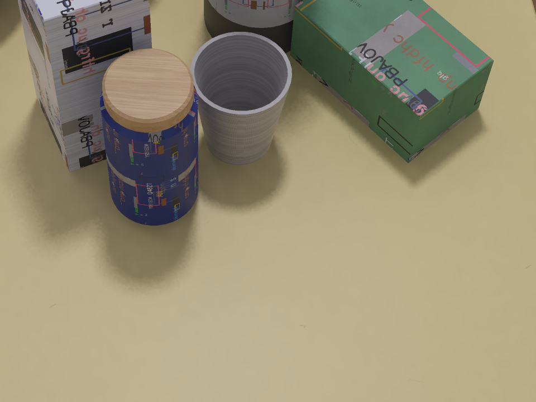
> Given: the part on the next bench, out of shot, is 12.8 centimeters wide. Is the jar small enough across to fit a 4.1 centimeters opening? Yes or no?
No.
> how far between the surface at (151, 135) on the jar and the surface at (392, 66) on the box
Roughly 20.8 centimeters.
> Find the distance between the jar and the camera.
Roughly 84.9 centimeters.
